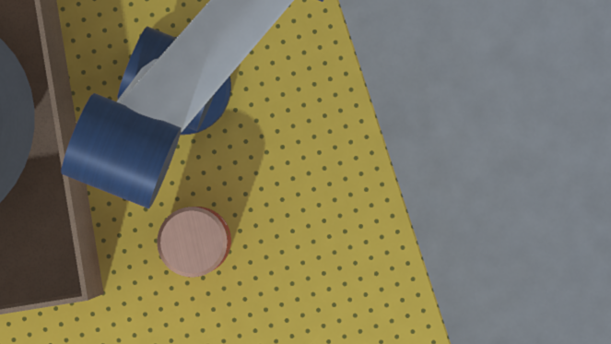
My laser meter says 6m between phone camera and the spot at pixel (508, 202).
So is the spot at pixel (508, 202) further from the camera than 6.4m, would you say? No
